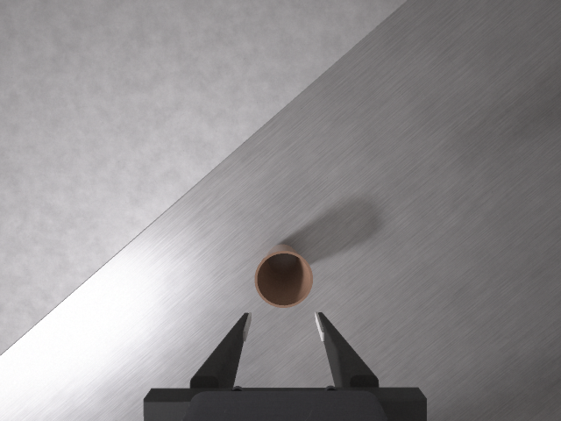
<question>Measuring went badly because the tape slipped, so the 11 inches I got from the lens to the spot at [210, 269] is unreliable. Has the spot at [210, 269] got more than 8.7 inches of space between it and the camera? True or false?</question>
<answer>True.</answer>
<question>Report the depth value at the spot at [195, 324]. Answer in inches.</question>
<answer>About 13.4 inches.</answer>
